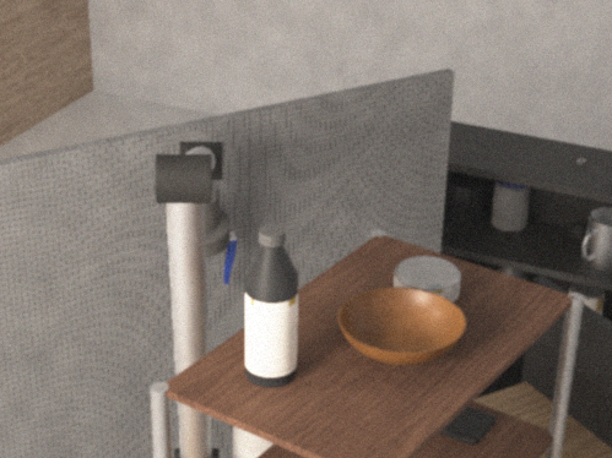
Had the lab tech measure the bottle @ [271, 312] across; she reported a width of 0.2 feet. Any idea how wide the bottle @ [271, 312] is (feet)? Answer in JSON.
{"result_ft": 0.2}
